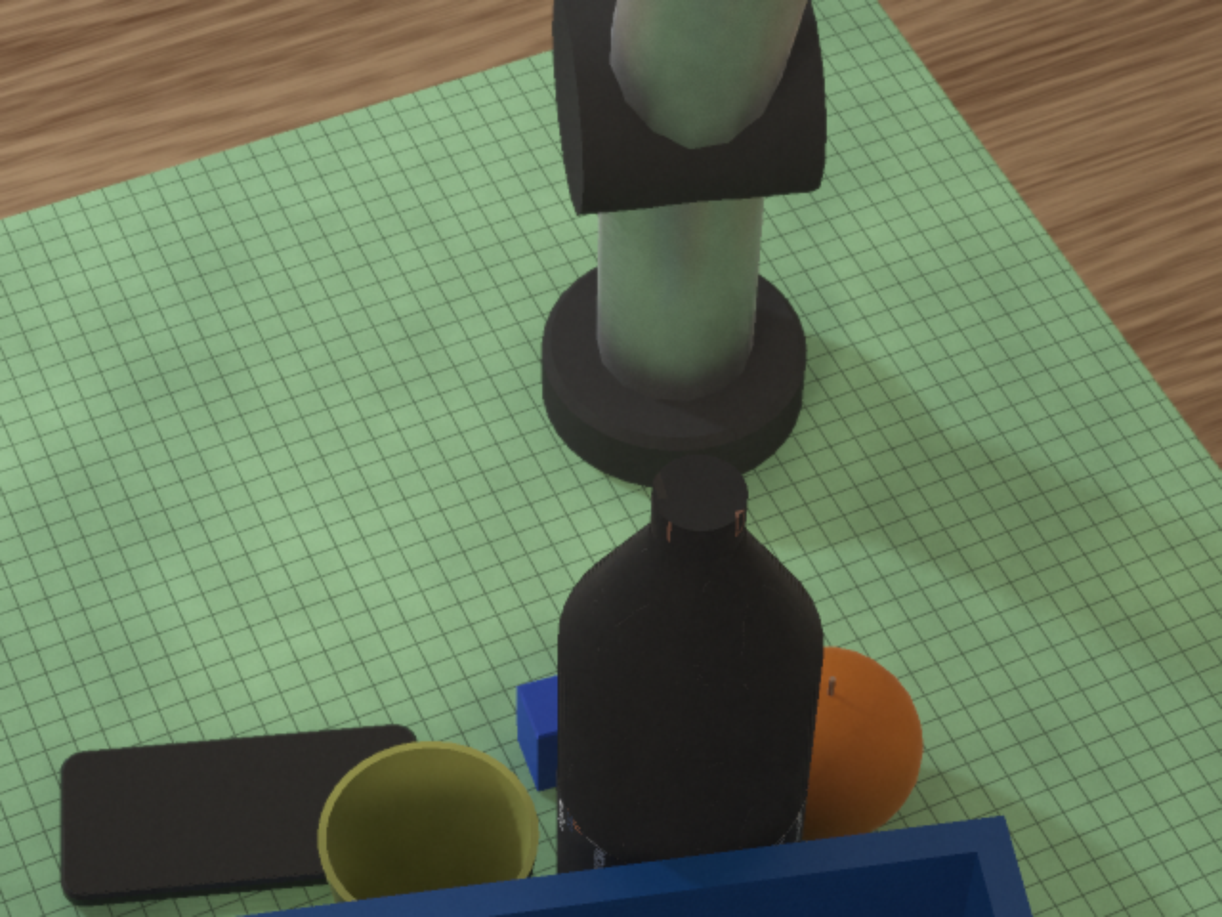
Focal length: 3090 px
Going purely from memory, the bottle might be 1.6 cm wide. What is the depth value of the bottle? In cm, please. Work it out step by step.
Physical span ≈ 8.6 cm
Edge pixels: (558, 663), (821, 663)
Apparent span = 821 − 558 = 263 px
Distance = focal length × physical span / apparent span = 3090 × 8.6 / 263 = 101.0 cm
